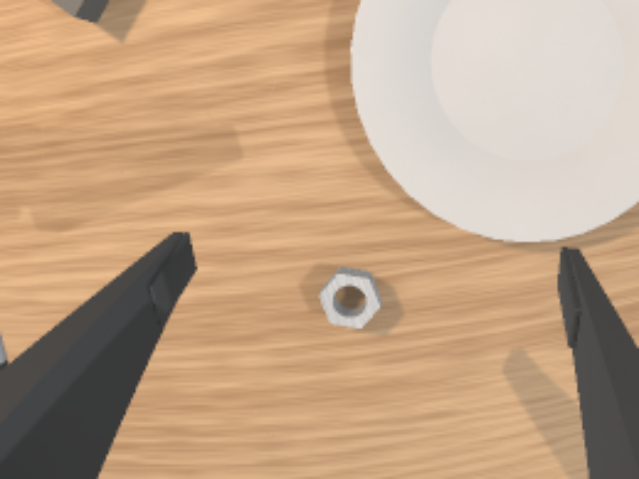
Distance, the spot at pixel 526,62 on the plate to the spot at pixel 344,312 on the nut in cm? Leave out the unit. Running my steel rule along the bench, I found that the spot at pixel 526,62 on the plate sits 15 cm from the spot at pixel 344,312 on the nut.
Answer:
15
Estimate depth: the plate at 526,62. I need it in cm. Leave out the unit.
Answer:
28
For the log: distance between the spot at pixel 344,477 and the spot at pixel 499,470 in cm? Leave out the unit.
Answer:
9
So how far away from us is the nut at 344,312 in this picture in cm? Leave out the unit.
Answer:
31
